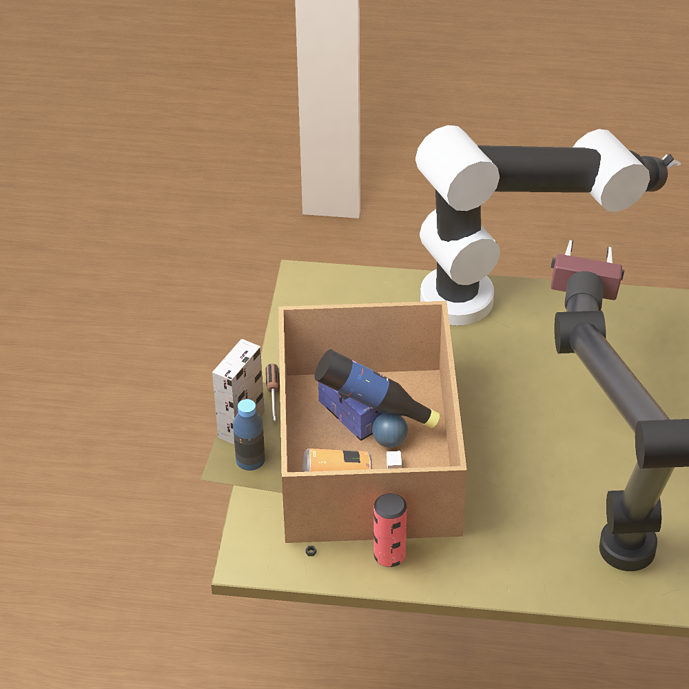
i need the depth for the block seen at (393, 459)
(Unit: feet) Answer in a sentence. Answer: The block seen at (393, 459) sits 10ft from the camera.
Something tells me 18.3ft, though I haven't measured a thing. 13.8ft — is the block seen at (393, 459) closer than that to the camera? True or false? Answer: true
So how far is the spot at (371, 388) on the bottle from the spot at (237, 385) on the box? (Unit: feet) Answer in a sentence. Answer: From the spot at (371, 388) on the bottle to the spot at (237, 385) on the box it is 0.8ft.
